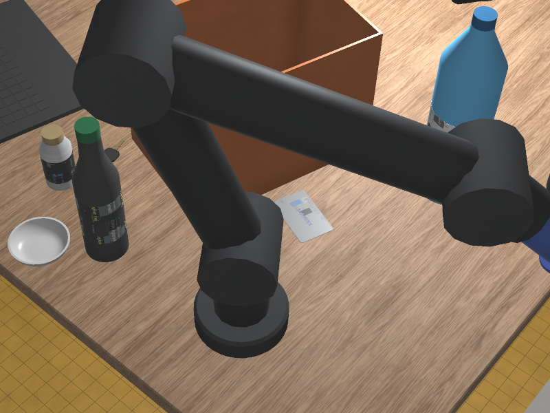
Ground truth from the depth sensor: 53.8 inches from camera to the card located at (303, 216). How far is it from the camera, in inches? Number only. 53.8
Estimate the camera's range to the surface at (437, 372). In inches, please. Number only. 47.4
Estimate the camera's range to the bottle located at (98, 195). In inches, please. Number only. 47.3
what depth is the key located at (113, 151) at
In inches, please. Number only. 56.6
